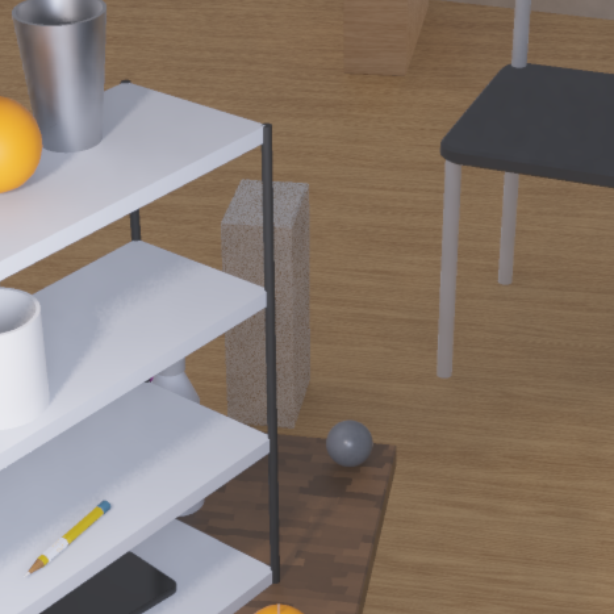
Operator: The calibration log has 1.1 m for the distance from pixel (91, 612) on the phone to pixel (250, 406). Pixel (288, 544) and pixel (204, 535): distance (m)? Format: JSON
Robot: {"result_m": 0.06}
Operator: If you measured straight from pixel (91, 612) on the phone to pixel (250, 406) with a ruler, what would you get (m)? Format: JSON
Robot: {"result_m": 1.1}
